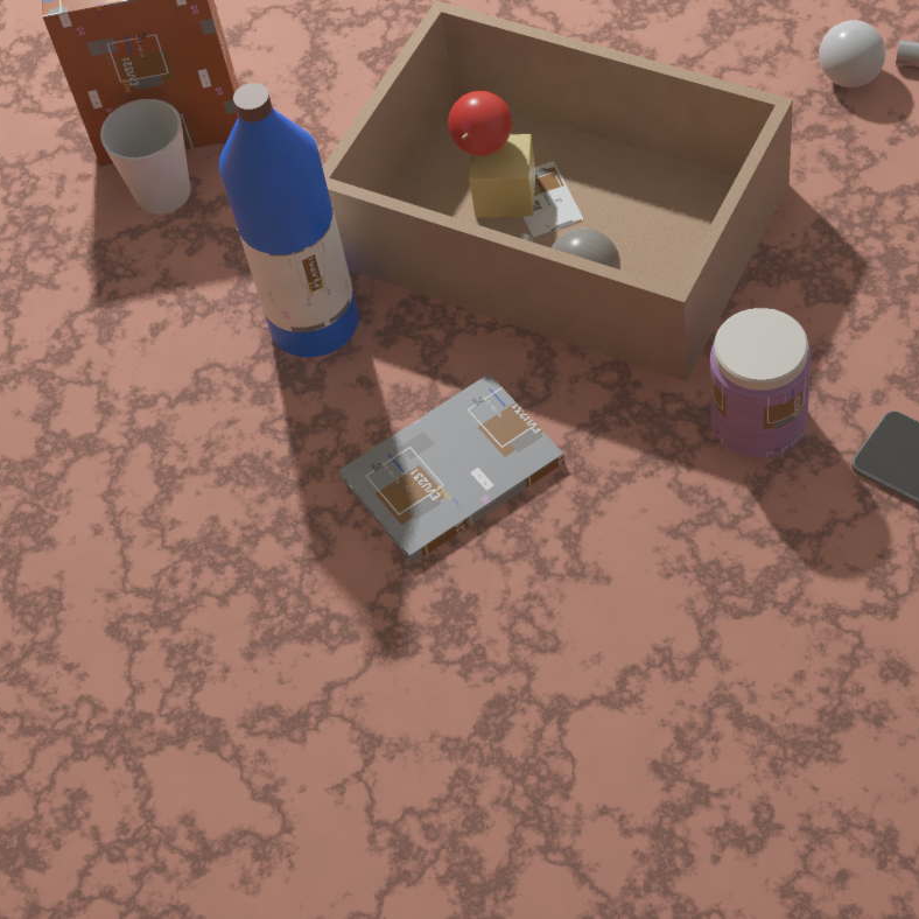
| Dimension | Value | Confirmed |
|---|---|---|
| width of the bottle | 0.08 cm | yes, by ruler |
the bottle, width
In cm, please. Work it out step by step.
0.08 cm can't be right, so I'll go by the picture.
Depth ≈ 175.0 cm
Edges: (238, 231), (331, 208)
Apparent size = √((331 - 238)² + (231 - 208)²) = 96 px
Focal length ≈ 1970 px
Actual size = depth × apparent size / focal length = 175.0 × 96 / 1970 = 8.5 cm
